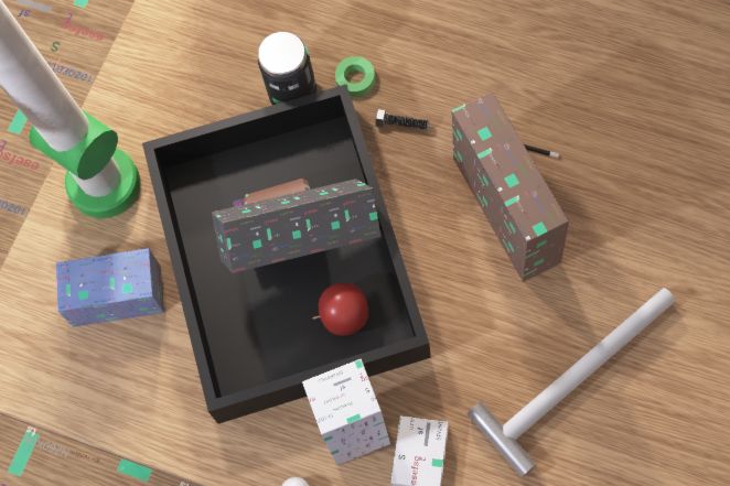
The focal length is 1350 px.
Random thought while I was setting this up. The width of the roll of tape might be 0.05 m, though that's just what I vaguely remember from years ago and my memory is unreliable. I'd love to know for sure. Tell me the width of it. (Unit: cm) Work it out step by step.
Distance ≈ 200.0 cm
Endpoints: (335, 76), (374, 76)
Size in the image = 374 − 335 = 39 px
True size = distance × size in the image / focal length = 200.0 × 39 / 1350 = 5.8 cm
